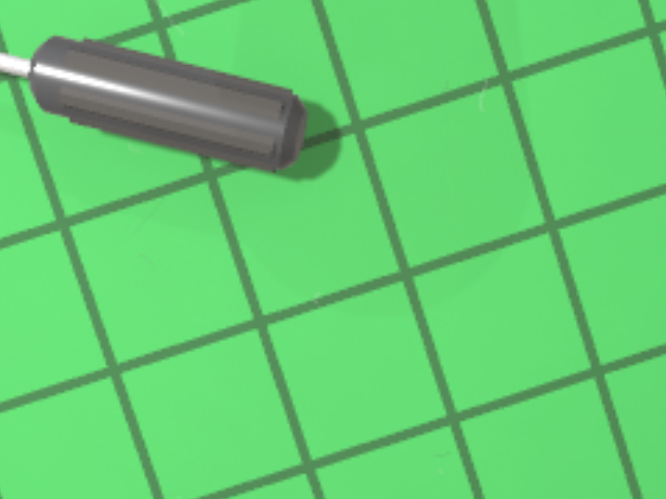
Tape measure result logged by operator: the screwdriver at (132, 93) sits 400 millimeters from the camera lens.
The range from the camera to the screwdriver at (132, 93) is 400 millimeters.
